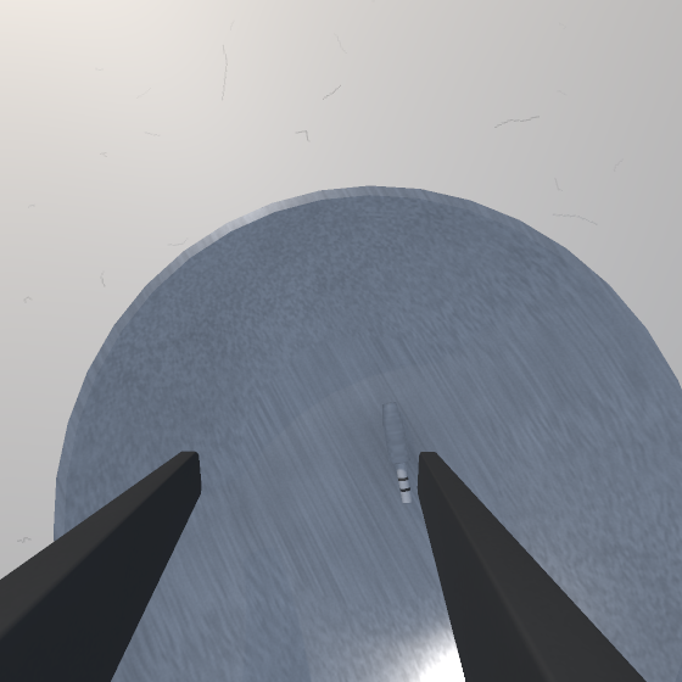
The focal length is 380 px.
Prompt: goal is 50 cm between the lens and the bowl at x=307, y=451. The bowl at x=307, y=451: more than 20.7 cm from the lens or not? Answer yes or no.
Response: no

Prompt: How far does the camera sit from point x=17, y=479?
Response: 14.6 cm from the camera.

